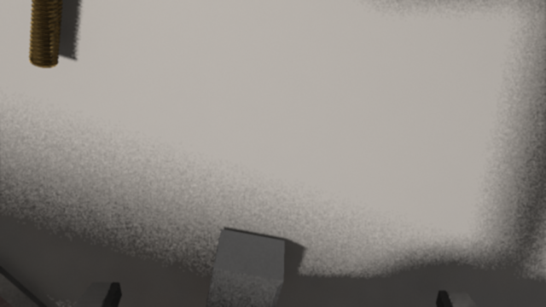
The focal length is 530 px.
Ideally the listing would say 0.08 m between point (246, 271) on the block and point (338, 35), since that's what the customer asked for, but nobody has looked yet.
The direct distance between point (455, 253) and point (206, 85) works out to 0.08 m.
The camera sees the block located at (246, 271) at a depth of 0.13 m.
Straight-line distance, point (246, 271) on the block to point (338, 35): 0.06 m.
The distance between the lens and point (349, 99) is 0.12 m.
